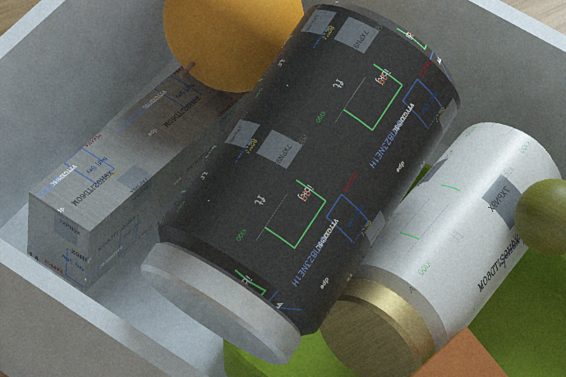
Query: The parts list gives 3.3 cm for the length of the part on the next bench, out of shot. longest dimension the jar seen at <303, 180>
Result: 15.8 cm.
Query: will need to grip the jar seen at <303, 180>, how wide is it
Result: 8 cm.
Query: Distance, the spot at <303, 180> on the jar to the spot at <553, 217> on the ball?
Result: 12.5 cm.
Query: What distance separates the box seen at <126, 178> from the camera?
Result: 72.4 cm.
